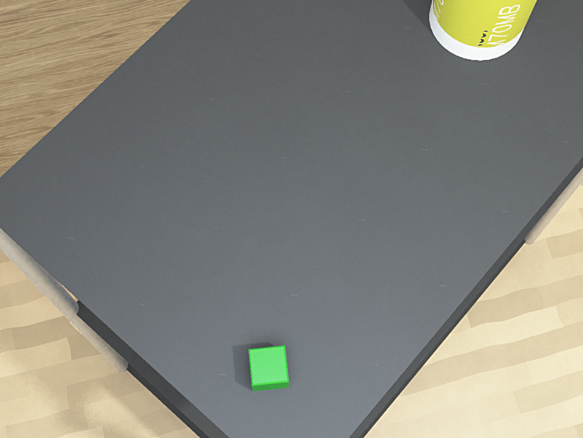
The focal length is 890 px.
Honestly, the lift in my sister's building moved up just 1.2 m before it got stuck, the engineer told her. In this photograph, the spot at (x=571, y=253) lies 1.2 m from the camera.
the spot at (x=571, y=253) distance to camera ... 1.2 m.
